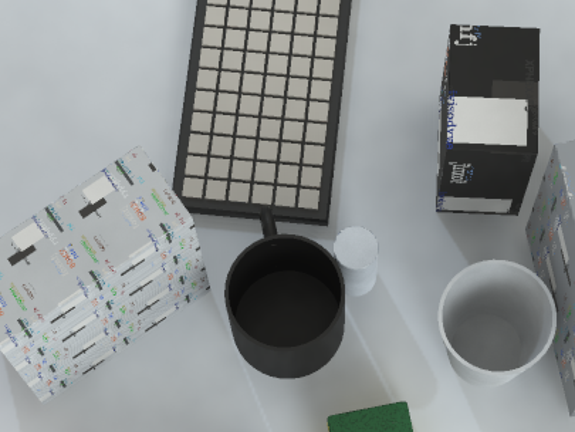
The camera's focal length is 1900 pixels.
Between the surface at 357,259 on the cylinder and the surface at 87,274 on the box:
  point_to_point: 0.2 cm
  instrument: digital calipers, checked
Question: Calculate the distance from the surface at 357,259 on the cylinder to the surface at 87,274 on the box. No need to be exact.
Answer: Roughly 0.2m. The 0.2 cm figure must have the wrong number or unit.

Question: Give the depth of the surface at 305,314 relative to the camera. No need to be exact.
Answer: Somewhere near 1.5m.

